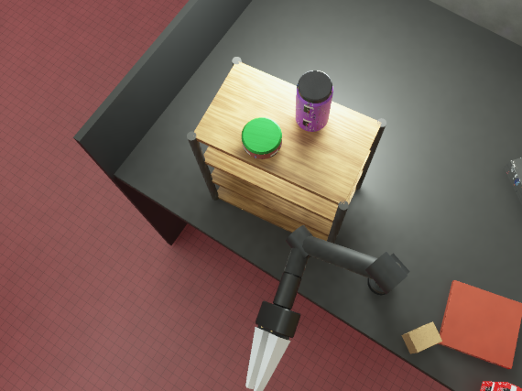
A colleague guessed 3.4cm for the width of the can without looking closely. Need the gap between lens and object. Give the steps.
Real size ≈ 8.1 cm
Endpoints: (242, 138), (281, 138)
Size in pixels = 281 - 242 = 39 px
Focal length ≈ 540 px
Distance from the camera = focal length * real size / size in pixels = 540 * 8.1 / 39 = 112.2 cm
